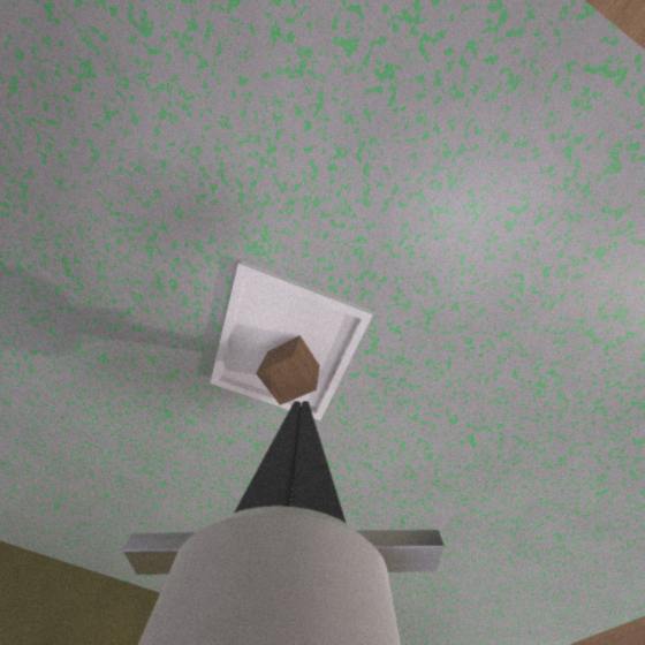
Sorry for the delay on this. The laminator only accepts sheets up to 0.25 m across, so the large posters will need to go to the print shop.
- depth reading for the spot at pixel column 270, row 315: 0.203 m
